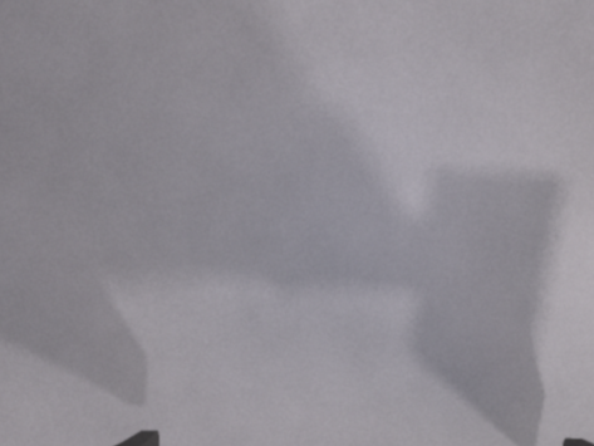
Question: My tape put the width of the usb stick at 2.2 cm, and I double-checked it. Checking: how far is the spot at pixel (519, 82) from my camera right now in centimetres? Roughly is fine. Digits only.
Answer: 11

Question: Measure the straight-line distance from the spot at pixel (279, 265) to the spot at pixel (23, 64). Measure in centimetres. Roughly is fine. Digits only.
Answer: 7

